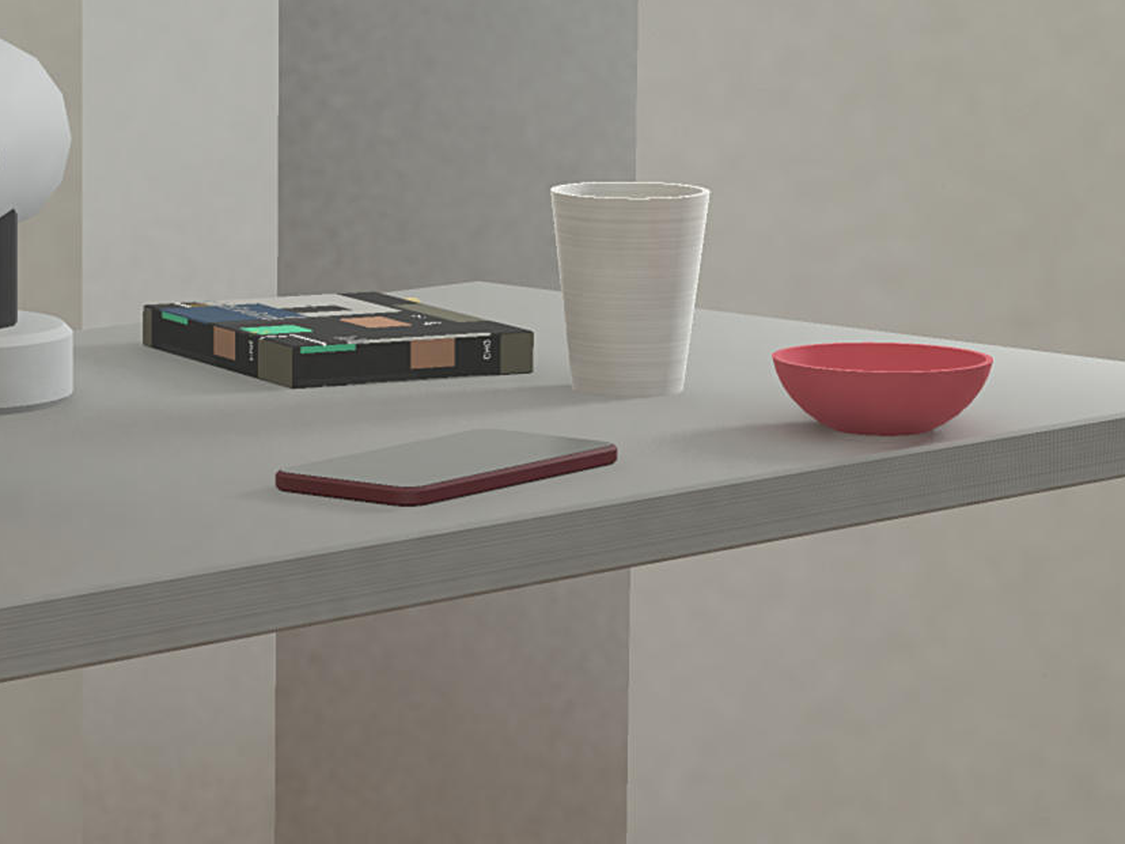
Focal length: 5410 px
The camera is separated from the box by 251 cm.
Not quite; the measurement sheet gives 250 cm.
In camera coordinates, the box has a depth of 250 cm.
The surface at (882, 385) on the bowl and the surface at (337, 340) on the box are 29 cm apart.
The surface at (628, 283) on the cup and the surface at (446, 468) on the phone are 27 cm apart.
